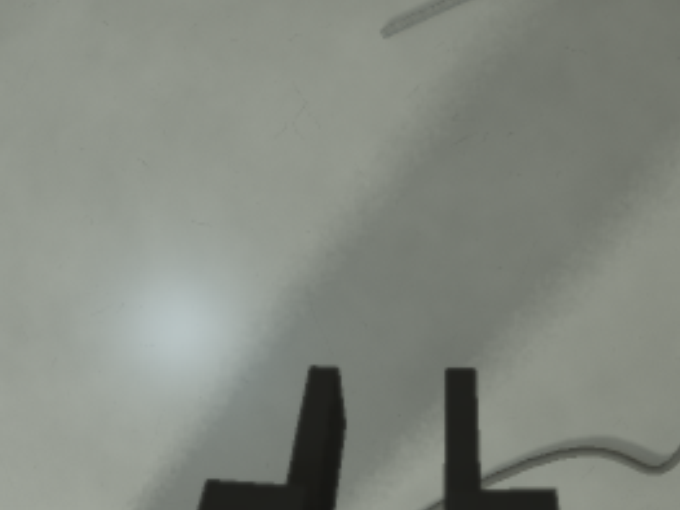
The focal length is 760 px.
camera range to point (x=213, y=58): 15.5 inches
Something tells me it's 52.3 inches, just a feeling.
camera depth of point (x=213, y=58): 15.5 inches
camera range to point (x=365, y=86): 14.9 inches
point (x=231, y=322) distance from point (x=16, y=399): 5.6 inches
